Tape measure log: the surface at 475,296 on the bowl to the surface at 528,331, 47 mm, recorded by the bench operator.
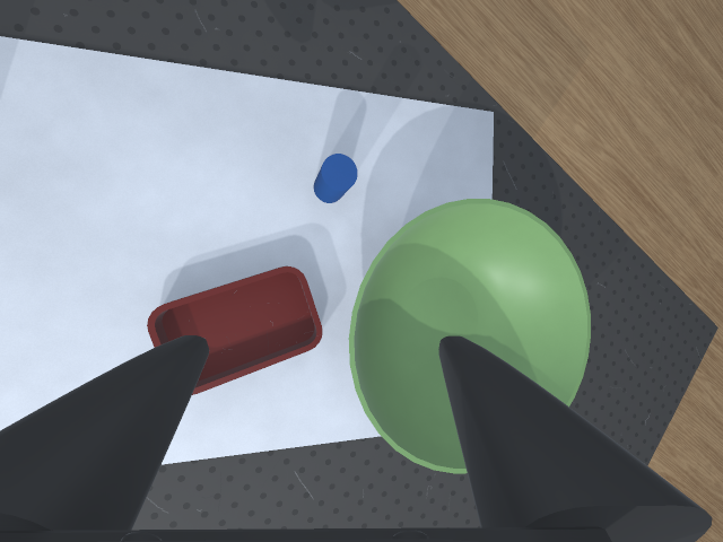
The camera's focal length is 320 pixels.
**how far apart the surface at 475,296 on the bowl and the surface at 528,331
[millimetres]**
47 millimeters

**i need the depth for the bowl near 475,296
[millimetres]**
260 millimeters

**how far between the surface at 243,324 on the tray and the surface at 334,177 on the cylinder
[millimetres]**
114 millimeters

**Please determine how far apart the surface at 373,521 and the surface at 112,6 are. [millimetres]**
394 millimeters

